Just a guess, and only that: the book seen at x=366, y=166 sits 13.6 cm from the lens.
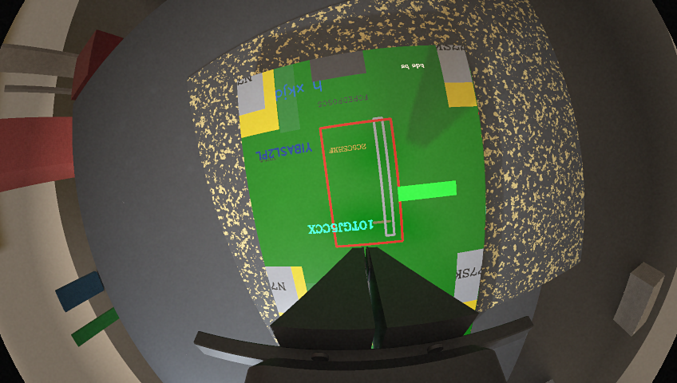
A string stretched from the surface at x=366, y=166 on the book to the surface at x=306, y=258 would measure 7 cm.
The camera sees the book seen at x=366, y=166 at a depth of 12.8 cm.
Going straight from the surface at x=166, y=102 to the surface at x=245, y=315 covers 21.5 cm.
